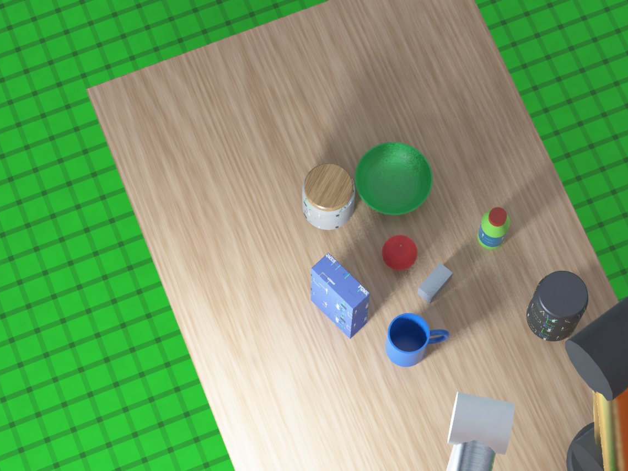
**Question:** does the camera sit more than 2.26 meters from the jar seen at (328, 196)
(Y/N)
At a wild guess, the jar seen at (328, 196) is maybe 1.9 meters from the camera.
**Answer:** Y

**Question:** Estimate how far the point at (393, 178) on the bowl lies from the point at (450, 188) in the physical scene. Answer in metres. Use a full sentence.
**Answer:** The straight-line distance between the point at (393, 178) on the bowl and the point at (450, 188) is 0.1 meters.

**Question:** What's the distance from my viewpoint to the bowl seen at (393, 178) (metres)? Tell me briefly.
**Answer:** The bowl seen at (393, 178) sits 2.99 meters from the camera.

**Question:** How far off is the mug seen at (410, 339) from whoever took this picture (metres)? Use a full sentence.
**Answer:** The distance from the camera to the mug seen at (410, 339) is 2.9 meters.

